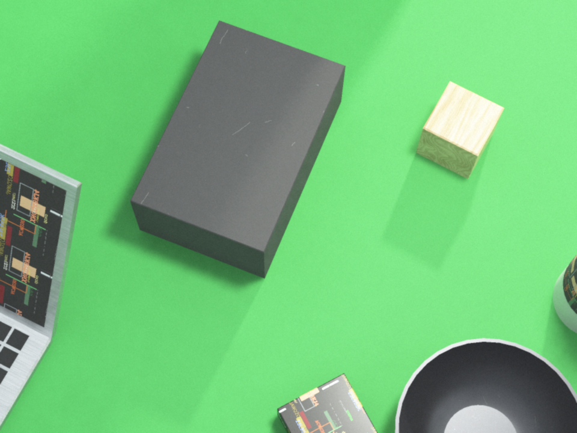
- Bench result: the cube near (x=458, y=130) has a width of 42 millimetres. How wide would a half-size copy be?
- 21 millimetres
